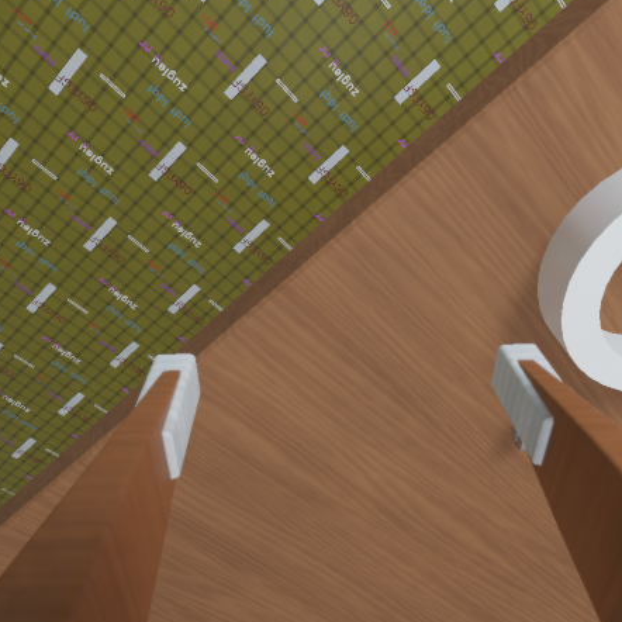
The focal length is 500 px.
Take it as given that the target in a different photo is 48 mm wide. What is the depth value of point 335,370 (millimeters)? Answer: 248 mm.
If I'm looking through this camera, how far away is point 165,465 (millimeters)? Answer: 91 mm.
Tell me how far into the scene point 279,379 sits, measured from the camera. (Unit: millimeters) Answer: 250 mm.
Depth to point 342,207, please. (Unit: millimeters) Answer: 228 mm.
